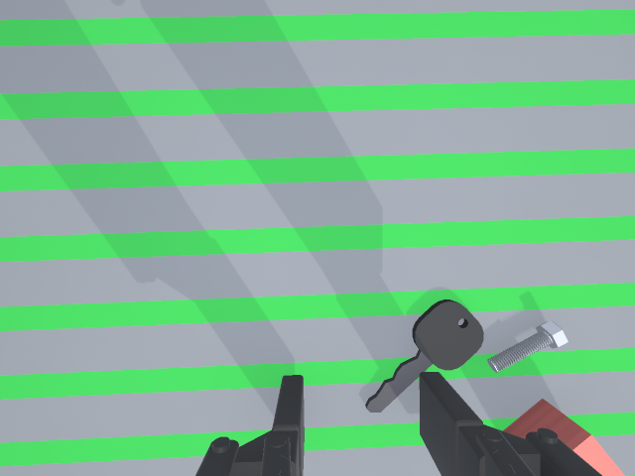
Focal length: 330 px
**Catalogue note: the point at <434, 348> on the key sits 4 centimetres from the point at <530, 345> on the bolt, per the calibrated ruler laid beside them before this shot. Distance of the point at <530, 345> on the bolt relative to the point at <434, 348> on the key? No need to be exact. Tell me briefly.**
Based on your figure, 4 centimetres.

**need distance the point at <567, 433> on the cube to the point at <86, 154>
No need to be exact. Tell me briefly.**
It comes to 23 centimetres.

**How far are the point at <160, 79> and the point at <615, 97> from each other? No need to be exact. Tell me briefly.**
20 centimetres

